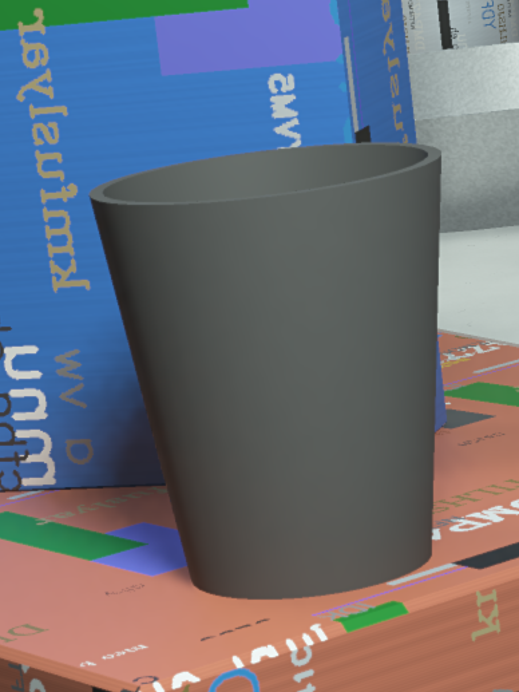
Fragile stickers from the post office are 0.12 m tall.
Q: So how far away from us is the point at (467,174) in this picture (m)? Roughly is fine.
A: 1.15 m.
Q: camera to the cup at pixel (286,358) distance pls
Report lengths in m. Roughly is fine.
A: 0.68 m.
